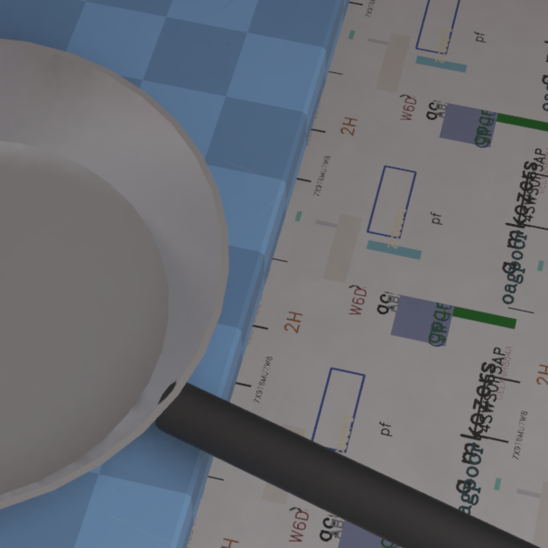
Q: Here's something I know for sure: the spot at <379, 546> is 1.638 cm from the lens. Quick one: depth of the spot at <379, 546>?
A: Roughly 1.638 meters. The 1.638 cm figure must have the wrong number or unit.
